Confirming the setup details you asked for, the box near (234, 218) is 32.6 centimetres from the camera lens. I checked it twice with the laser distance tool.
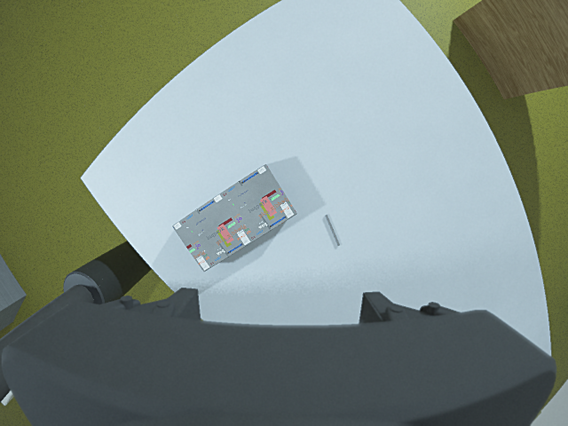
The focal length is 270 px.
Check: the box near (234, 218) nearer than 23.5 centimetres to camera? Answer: no
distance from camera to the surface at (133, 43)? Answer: approx. 90.5 centimetres
